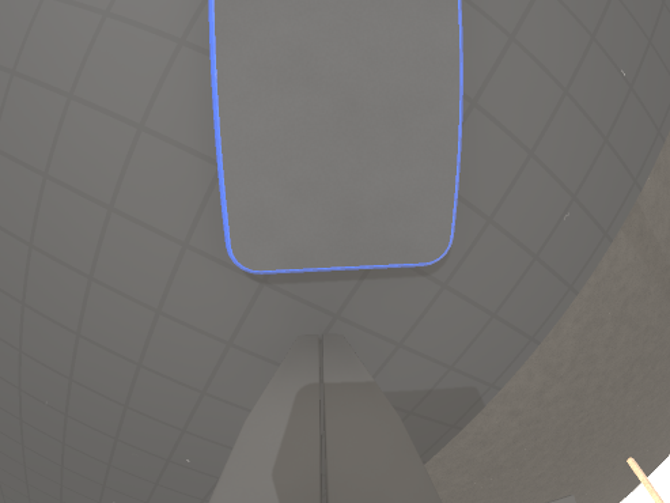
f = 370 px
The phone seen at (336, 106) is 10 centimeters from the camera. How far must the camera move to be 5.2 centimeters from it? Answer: 4.8 centimeters.
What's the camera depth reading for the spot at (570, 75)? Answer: Roughly 11 centimeters.
